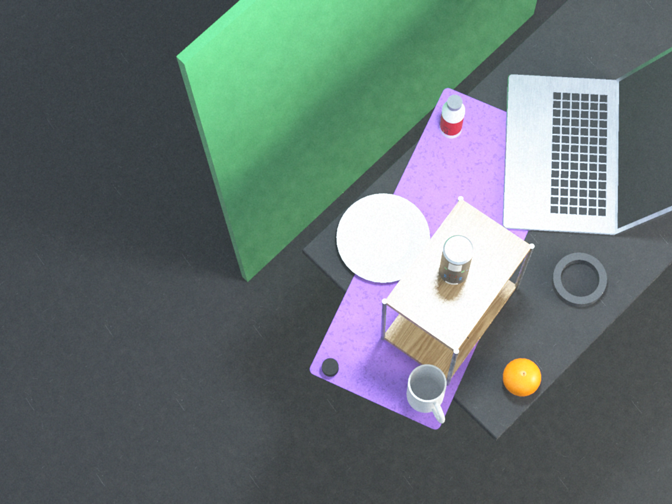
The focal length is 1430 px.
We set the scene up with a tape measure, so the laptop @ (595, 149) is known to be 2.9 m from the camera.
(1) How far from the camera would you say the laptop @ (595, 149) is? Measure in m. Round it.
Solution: 2.9 m
